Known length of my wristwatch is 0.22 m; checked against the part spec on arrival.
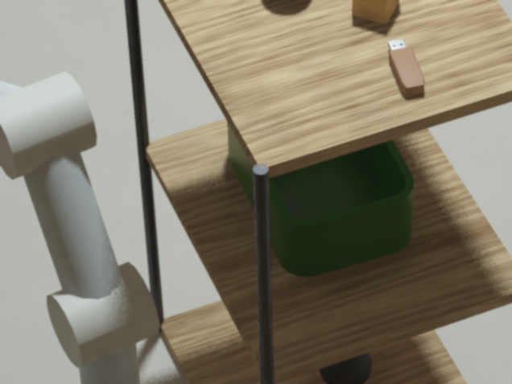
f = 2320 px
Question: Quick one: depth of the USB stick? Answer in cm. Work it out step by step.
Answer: Physical size ≈ 2.0 cm
Opposite edges: (393, 71), (417, 62)
Size in pixels = sqrt((417 - 393)^2 + (71 - 62)^2) = 26 px
Depth = focal length * physical size / size in pixels = 2320 * 2.0 / 26 = 178.5 cm
